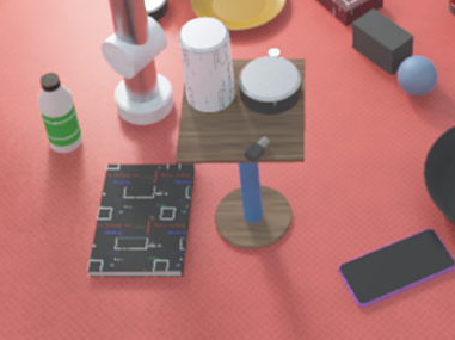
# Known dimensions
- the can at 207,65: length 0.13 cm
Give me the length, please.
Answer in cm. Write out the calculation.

0.13 cm can't be right, so I'll go by the picture.
Distance from the camera: about 147.5 cm
Edges: (201, 18), (213, 111)
Size in pixels = sqrt((213 - 201)^2 + (111 - 18)^2) = 94 px
Focal length: about 1110 px
Actual size = distance from the camera * size in pixels / focal length = 147.5 * 94 / 1110 = 12.5 cm
